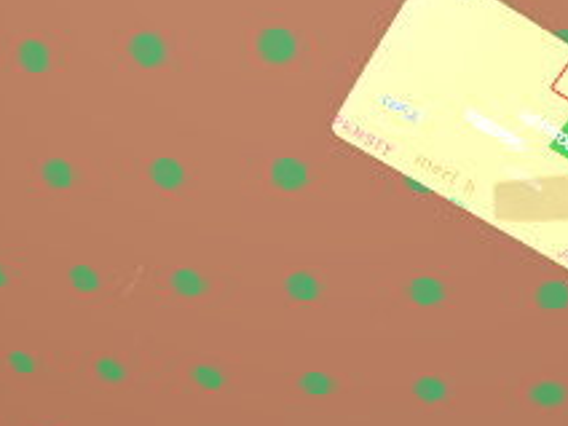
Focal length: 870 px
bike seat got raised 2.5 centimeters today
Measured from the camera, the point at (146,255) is 27 centimeters away.
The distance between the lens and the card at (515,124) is 22 centimeters.
